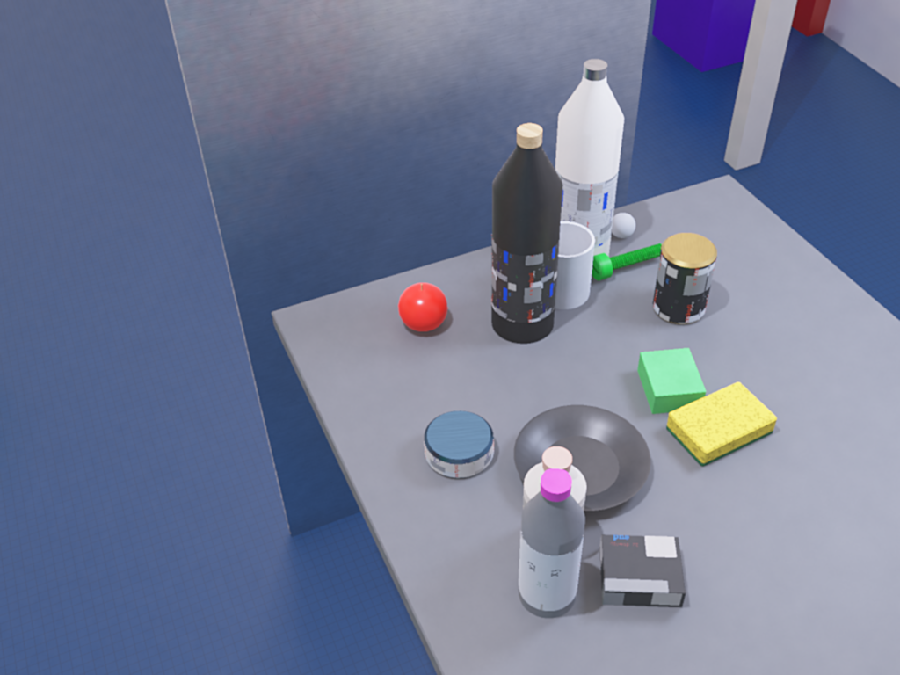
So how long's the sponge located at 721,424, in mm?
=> 118 mm
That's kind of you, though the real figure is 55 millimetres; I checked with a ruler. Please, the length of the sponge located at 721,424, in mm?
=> 55 mm
